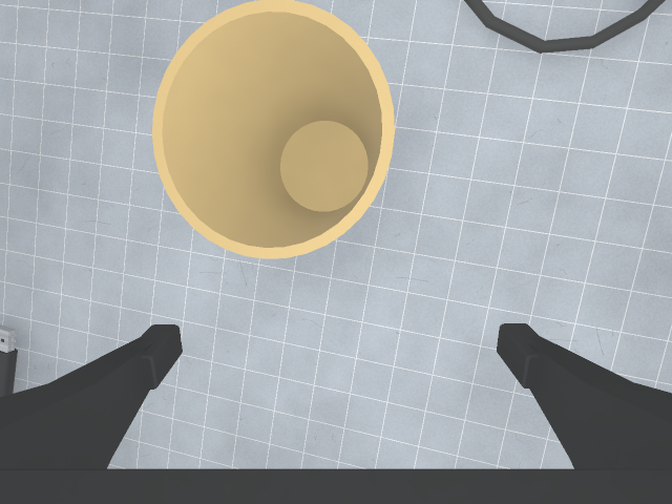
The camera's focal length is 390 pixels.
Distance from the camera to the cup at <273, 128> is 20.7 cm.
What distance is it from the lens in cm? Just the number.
20.7
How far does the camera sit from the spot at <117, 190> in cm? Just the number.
25.6
